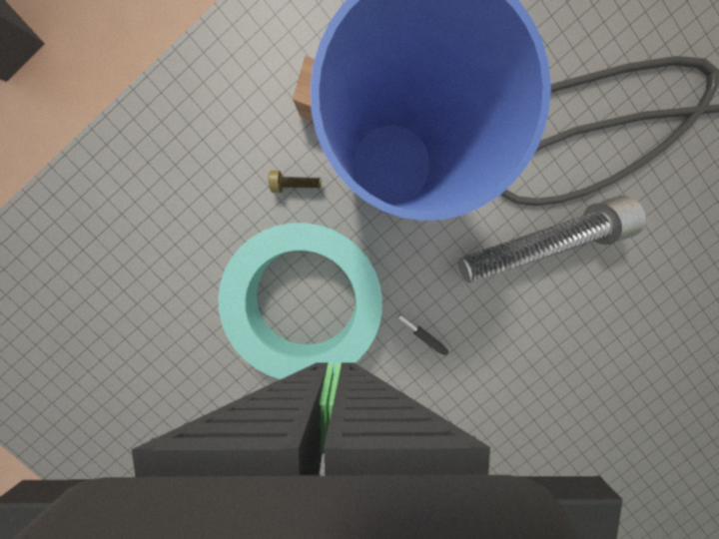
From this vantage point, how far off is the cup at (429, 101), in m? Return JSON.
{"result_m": 0.161}
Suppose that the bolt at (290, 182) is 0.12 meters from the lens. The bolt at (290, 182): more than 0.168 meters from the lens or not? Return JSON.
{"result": false}
